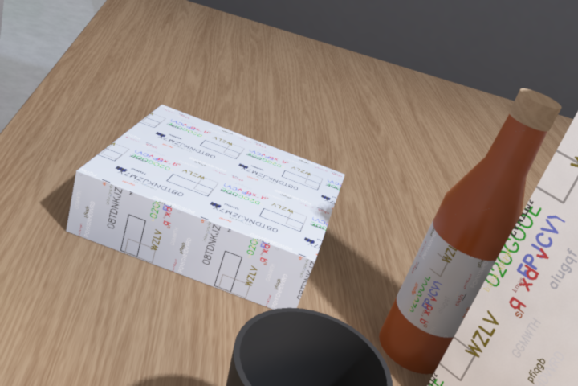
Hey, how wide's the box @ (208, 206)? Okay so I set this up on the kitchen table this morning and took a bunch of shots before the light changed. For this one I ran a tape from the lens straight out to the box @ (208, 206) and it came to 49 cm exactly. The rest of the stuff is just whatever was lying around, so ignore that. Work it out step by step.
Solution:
Distance from the camera = 49.0 cm (as stated)
Endpoints: (91, 159), (319, 245)
Span in the image = √((319 − 91)² + (245 − 159)²) = 244 px
Focal length ≈ 650 px
Actual span = distance from the camera × span in the image / focal length = 49.0 × 244 / 650 = 18.4 cm
